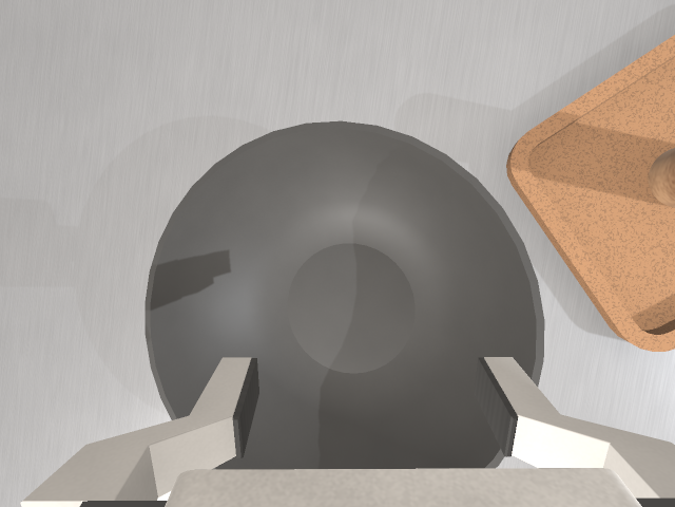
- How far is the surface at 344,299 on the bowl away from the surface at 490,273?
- 8.3 cm
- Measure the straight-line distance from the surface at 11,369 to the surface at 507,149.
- 35.7 cm
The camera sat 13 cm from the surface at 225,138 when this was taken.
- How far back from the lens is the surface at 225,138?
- 13 cm
